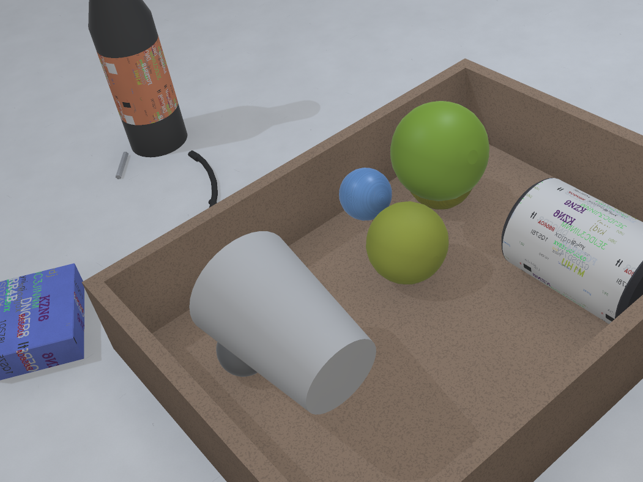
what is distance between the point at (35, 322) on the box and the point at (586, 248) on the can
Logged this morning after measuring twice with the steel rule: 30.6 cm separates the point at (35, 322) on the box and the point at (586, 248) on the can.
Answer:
30.6 cm.
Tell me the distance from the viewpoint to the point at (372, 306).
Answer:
45.6 cm.
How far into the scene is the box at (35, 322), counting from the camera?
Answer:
45.9 cm.
